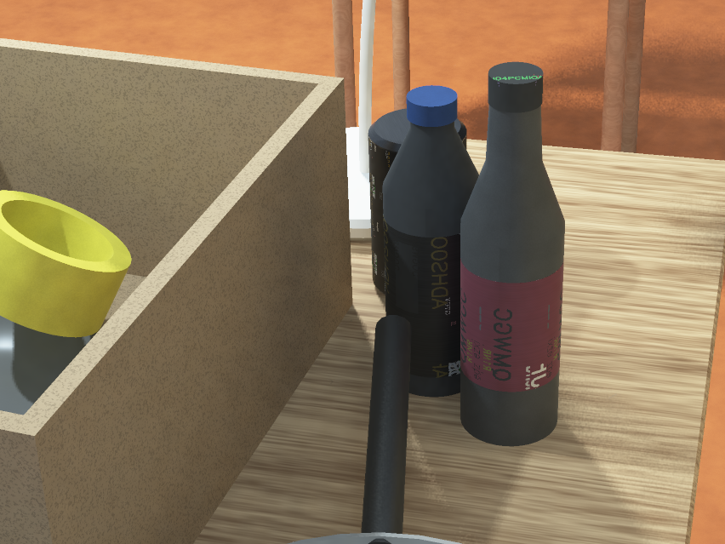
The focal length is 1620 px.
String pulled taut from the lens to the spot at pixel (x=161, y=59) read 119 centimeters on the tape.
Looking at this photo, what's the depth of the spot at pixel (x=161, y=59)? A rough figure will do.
119 centimeters.

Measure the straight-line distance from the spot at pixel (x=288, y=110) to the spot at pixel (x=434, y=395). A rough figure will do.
23 centimeters.

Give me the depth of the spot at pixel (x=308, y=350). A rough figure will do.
116 centimeters.

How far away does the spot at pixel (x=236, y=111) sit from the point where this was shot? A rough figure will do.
118 centimeters.

